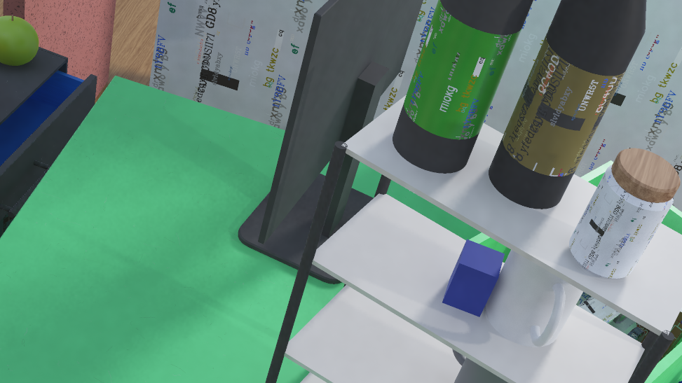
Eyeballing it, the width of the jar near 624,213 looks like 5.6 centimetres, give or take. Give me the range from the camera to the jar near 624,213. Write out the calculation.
True span ≈ 6.2 cm
Edges: (591, 196), (656, 230)
Span in pixels = √((656 − 591)² + (230 − 196)²) = 73 px
Focal length ≈ 990 px
Depth = focal length × true span ÷ span in pixels = 990 × 6.2 ÷ 73 = 84.1 cm
